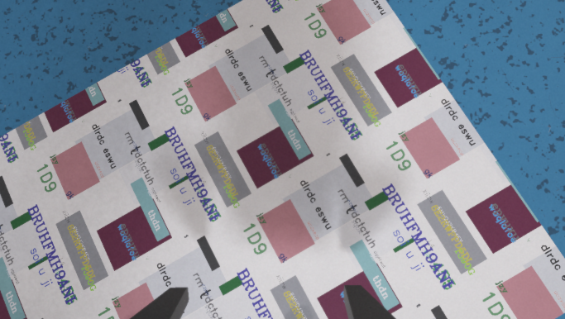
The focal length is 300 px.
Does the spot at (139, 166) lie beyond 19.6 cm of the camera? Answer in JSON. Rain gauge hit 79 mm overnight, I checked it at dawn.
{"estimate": false}

